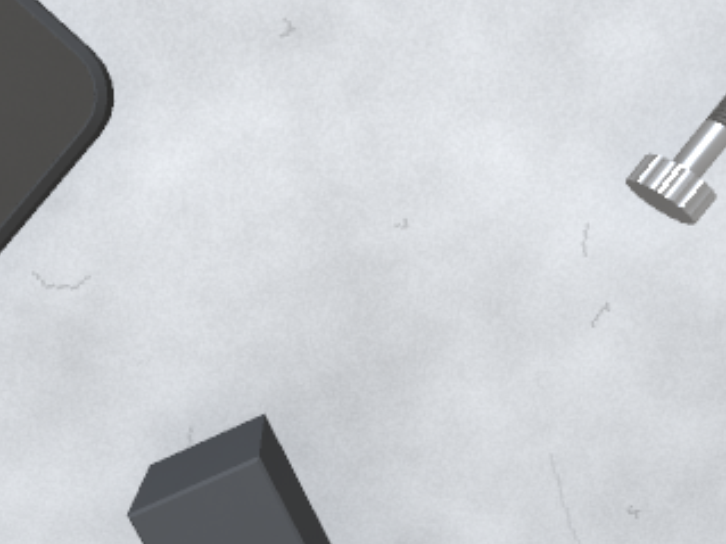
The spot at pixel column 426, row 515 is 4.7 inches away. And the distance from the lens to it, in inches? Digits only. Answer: 4.7
